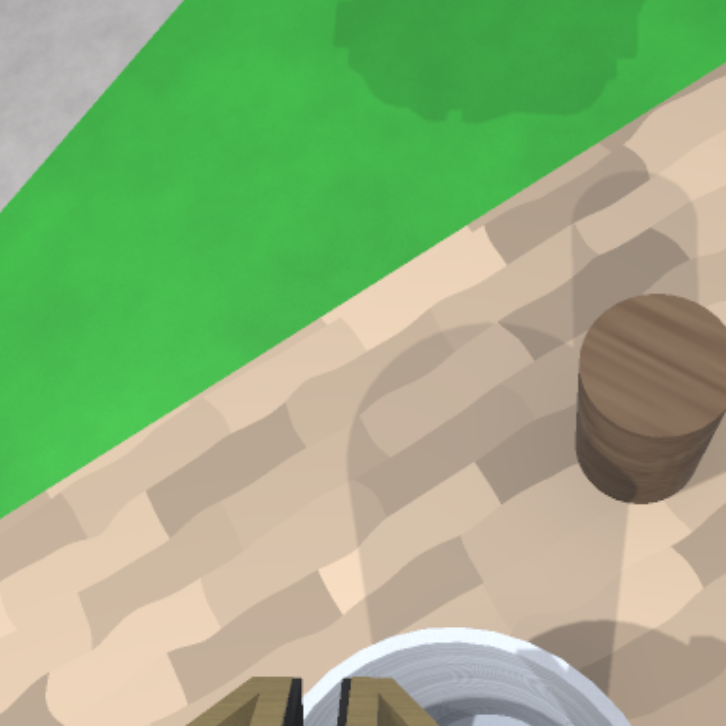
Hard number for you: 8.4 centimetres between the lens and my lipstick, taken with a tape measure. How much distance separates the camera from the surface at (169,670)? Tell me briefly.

It's roughly 31.2 centimetres from the lens.

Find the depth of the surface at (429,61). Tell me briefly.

It's 38.6 centimetres away.

